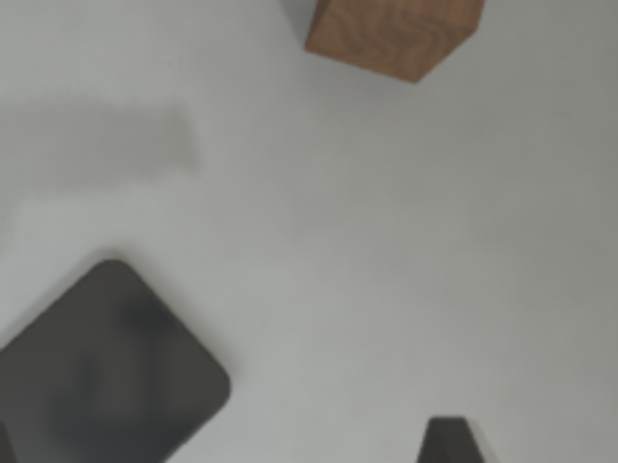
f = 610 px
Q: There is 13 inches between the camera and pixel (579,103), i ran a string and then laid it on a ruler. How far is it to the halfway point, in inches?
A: 6.5
